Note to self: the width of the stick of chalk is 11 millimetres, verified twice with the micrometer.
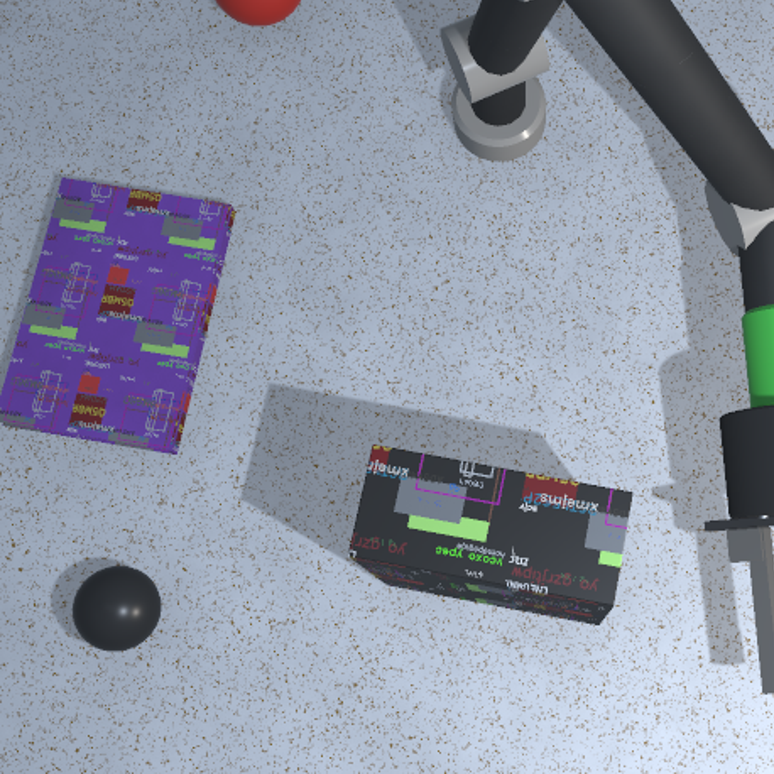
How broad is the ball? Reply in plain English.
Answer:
I'd say 55 millimetres.
